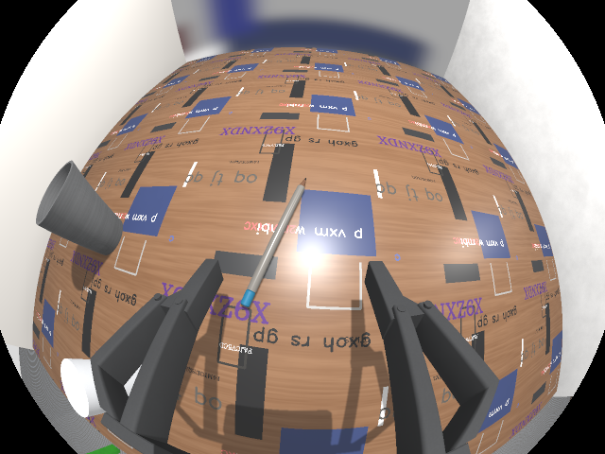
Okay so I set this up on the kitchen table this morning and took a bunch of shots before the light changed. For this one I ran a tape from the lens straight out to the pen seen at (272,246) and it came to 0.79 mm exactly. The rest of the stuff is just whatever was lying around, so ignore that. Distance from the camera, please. Roughly 162 mm. The 0.79 mm figure must have the wrong number or unit.
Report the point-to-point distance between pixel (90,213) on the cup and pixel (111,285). 84 mm
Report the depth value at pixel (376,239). 174 mm
